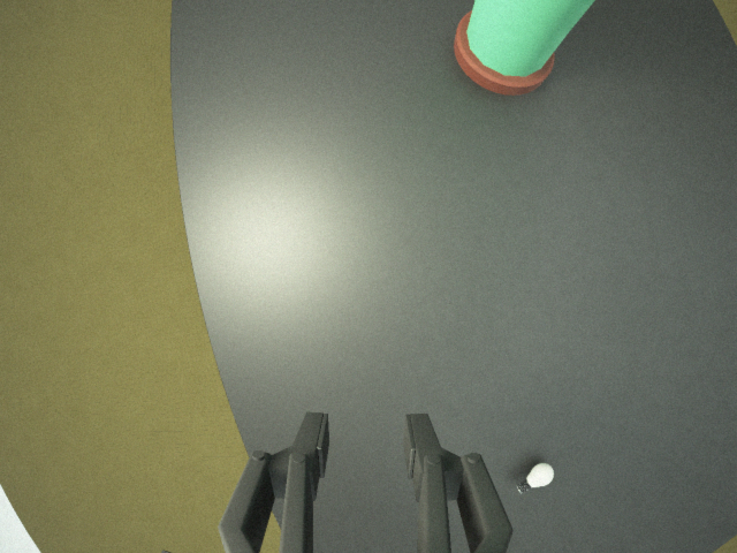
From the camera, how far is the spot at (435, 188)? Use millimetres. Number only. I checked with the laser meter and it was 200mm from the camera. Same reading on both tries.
200

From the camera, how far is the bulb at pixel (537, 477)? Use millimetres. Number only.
192

